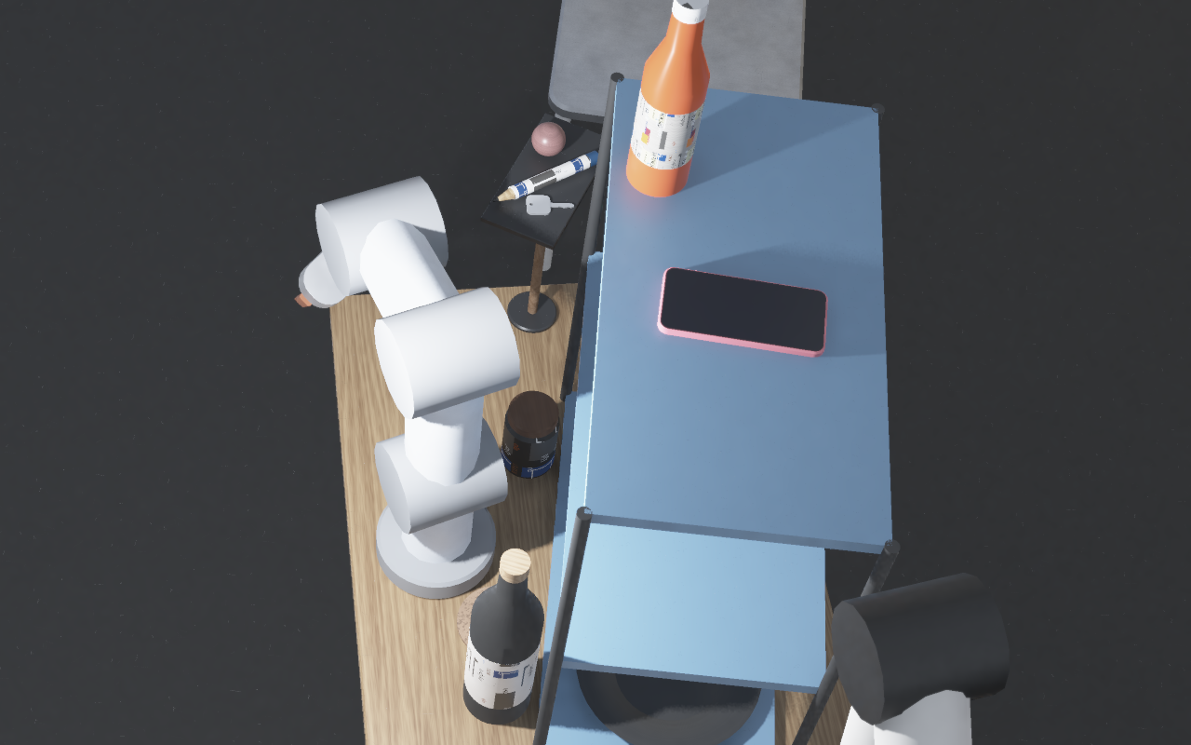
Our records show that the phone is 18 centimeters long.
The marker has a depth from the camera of 257 centimeters.
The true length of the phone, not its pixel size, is 18 centimeters.
